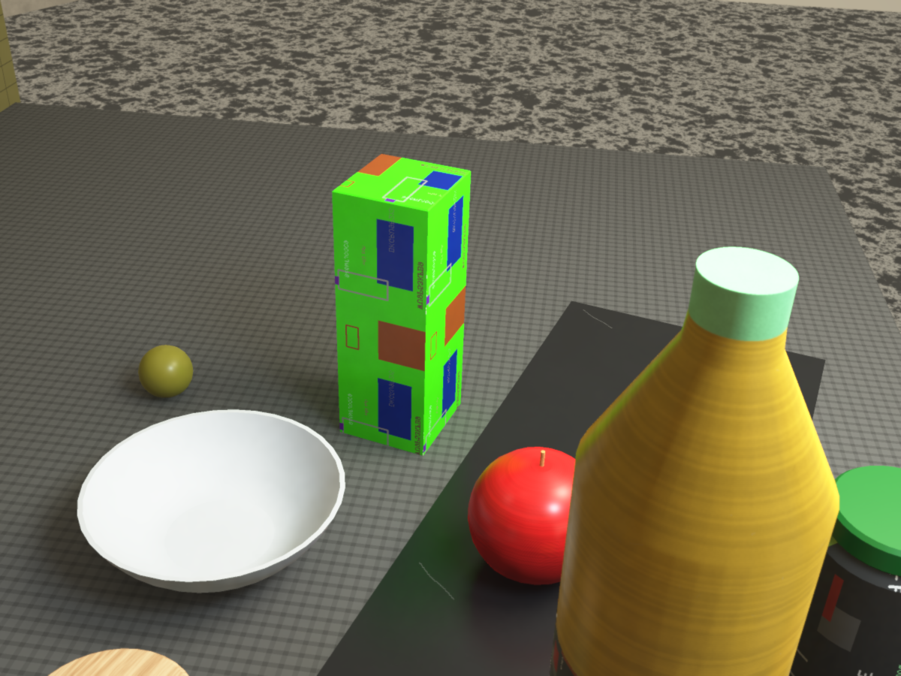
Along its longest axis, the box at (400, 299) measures 20.2 cm.
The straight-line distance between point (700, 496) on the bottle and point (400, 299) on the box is 37.6 cm.
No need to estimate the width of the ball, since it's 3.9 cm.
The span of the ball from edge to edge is 3.9 cm.
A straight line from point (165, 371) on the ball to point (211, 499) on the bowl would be 12.5 cm long.
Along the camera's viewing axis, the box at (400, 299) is 66.9 cm out.
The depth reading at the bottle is 31.3 cm.
